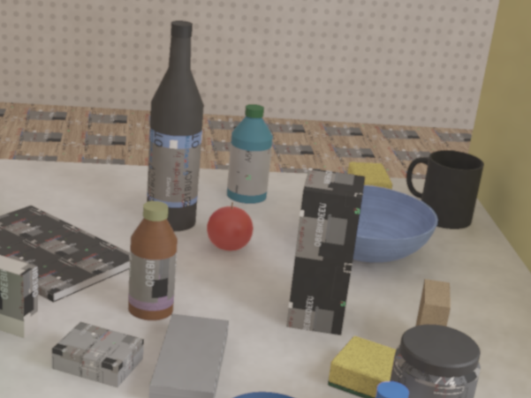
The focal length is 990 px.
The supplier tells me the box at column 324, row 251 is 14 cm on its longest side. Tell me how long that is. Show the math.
Real span = 14.0 cm, as given
So the length is 14.0 cm.
